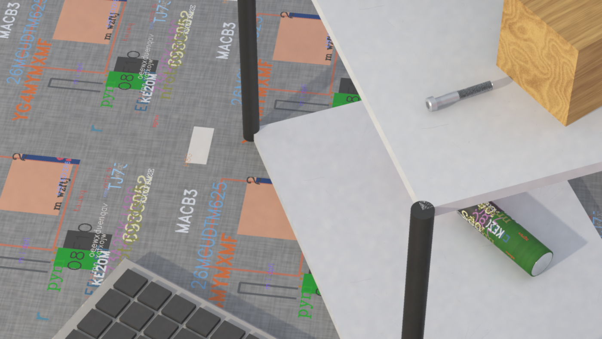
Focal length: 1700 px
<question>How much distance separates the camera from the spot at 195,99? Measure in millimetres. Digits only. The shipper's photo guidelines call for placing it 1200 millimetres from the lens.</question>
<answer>1220</answer>
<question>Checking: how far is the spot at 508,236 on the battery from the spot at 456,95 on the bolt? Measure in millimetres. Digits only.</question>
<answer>255</answer>
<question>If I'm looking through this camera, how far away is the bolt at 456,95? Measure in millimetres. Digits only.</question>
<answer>868</answer>
